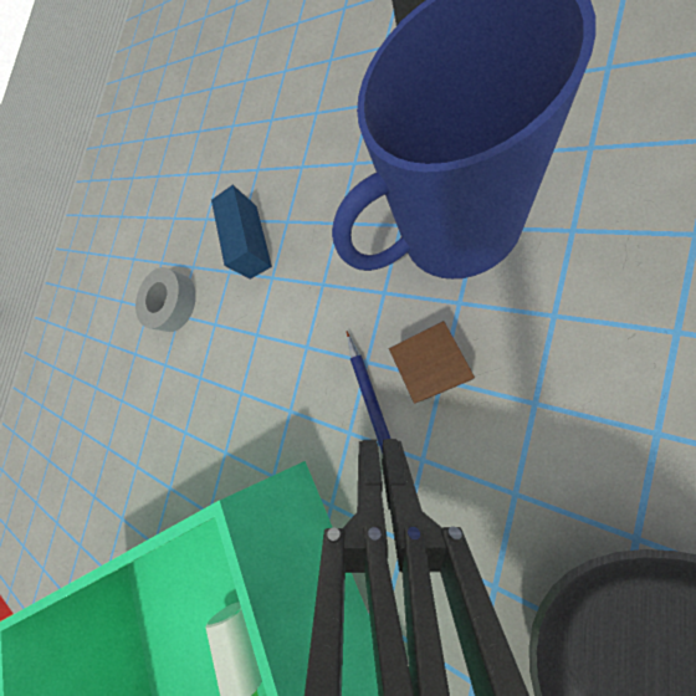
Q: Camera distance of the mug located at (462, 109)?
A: 0.146 m
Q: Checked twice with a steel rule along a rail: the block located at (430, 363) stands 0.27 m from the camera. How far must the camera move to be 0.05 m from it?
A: 0.22 m
